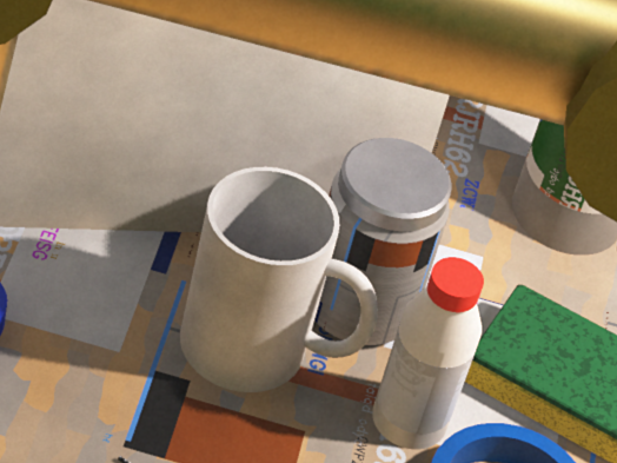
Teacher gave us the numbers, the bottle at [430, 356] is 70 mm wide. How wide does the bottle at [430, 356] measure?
70 mm.

